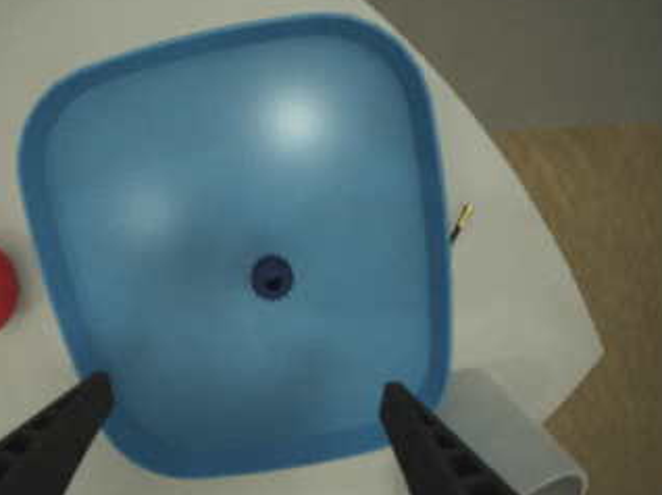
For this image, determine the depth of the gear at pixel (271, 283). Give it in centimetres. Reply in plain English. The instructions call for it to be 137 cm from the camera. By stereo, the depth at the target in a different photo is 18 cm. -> The distance from the camera to the gear at pixel (271, 283) is 18.7 cm.
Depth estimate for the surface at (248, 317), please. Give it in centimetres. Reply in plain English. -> The z-distance from the camera to the surface at (248, 317) is 19.5 cm.
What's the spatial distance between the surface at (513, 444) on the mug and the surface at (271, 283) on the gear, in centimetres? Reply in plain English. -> In the real scene, the surface at (513, 444) on the mug and the surface at (271, 283) on the gear are separated by 15.3 cm, point to point.
